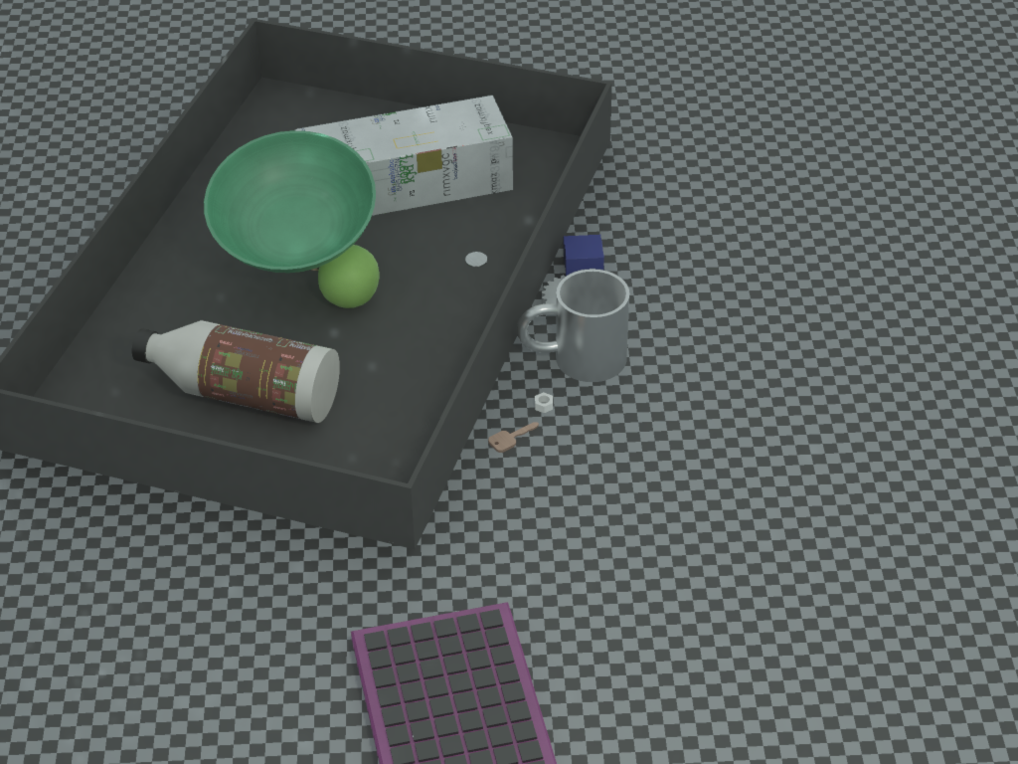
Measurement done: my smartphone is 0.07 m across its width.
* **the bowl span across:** 0.16 m
